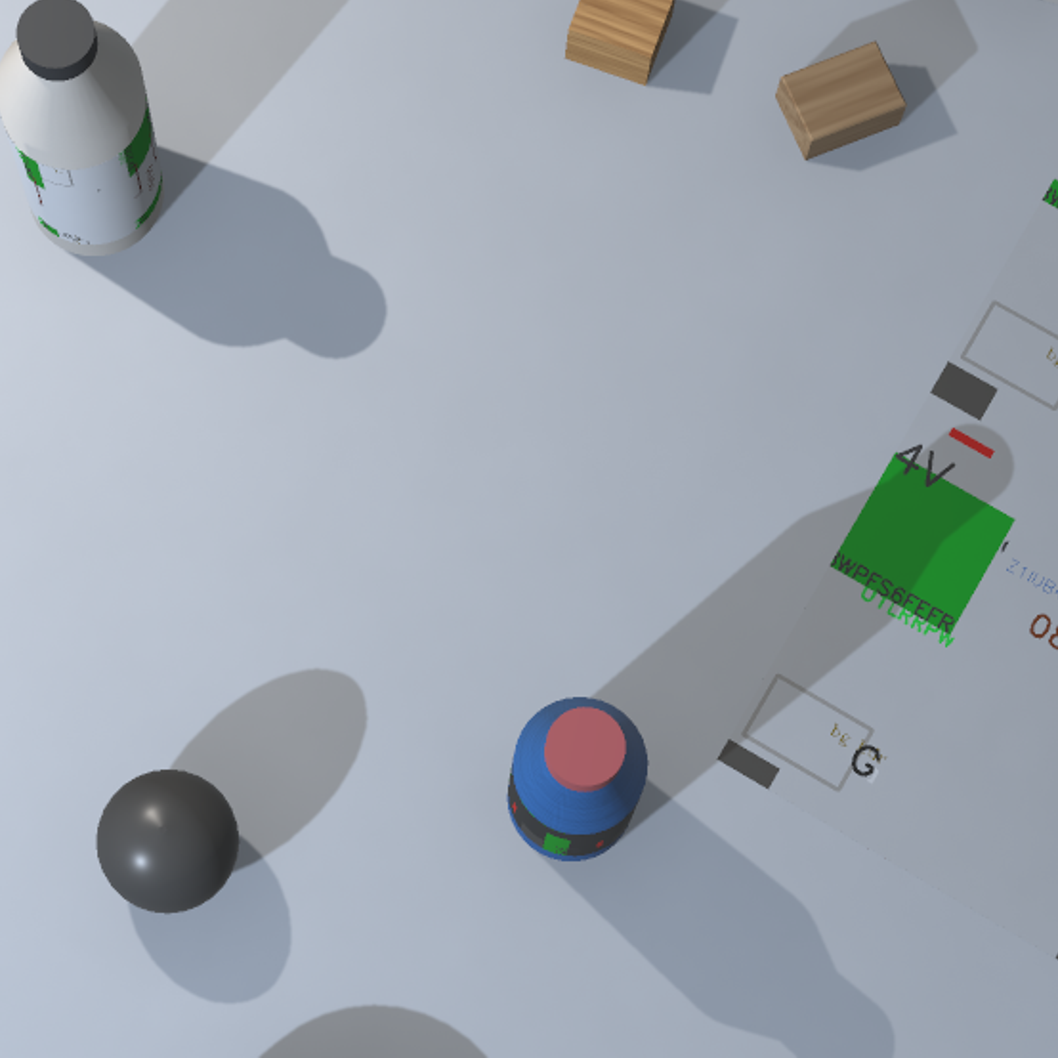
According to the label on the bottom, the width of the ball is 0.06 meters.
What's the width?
0.06 meters

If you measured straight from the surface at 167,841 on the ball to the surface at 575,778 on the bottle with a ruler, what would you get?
About 0.18 meters

